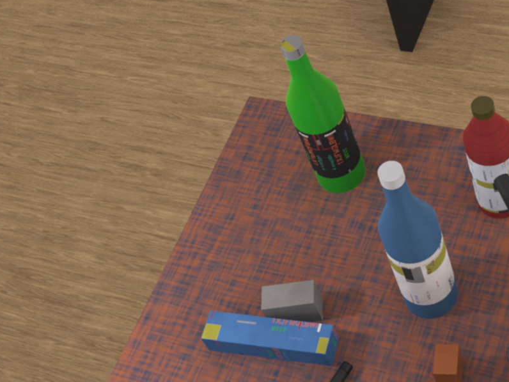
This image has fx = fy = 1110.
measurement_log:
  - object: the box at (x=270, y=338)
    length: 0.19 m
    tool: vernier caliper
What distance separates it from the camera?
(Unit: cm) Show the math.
Physical size ≈ 19.0 cm (your figure)
Edges: (204, 329), (336, 346)
Apparent size = √((336 - 204)² + (346 - 329)²) = 133 px
Depth = focal length · physical size / apparent size = 1110 · 19.0 / 133 = 158.6 cm
